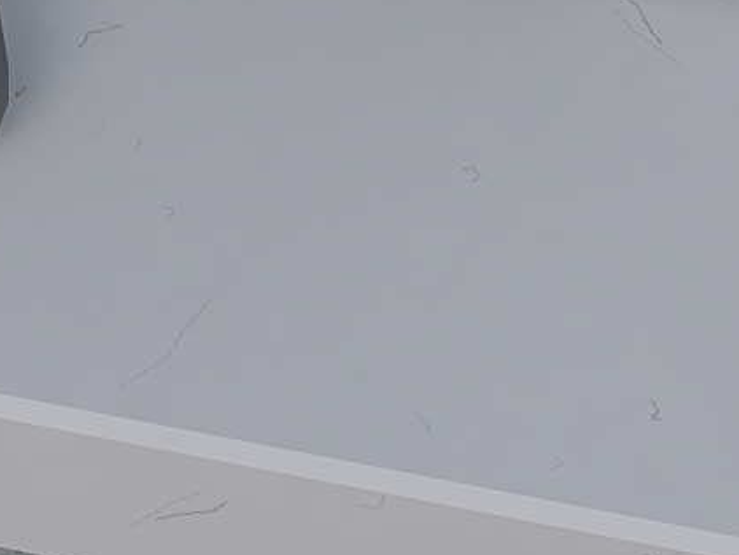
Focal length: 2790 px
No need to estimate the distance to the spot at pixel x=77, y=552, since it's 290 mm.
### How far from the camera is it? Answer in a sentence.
The range from the camera to the spot at pixel x=77, y=552 is 290 mm.

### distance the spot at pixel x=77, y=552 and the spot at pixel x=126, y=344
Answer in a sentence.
The 3D distance between the spot at pixel x=77, y=552 and the spot at pixel x=126, y=344 comes to 24 mm.

